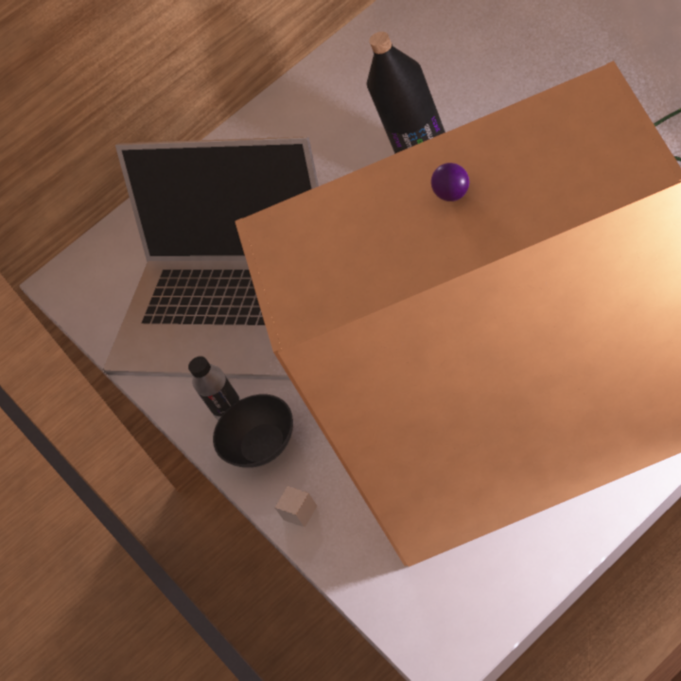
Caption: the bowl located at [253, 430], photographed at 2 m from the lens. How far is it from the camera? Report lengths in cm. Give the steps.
Depth ≈ 200.0 cm (your figure)
So the depth is 200.0 cm.
